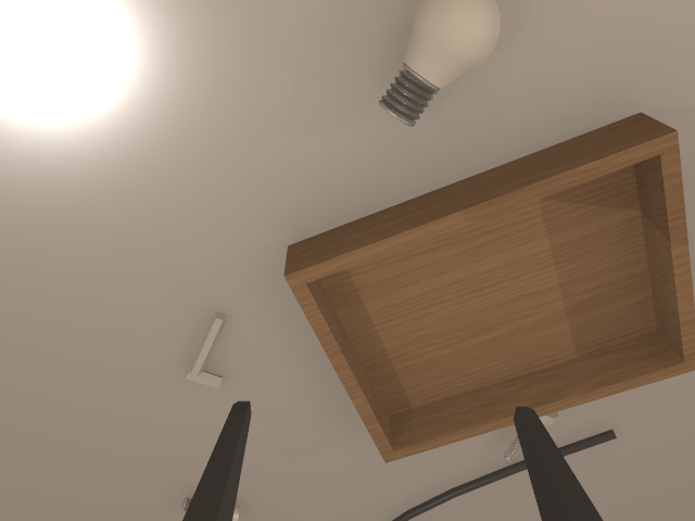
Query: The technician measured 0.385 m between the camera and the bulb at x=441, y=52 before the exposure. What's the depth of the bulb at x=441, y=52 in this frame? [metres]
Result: 0.385 m
